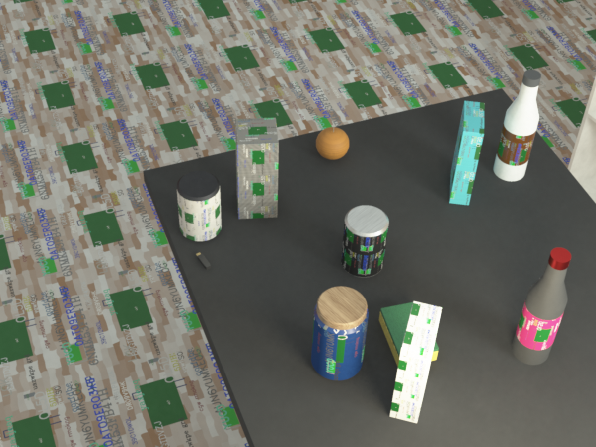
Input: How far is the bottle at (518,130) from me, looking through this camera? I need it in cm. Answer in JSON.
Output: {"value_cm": 183}
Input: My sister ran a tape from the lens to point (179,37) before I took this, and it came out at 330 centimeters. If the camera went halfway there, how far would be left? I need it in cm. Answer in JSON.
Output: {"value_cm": 165}
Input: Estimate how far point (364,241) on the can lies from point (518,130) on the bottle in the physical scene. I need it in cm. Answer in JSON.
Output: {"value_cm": 39}
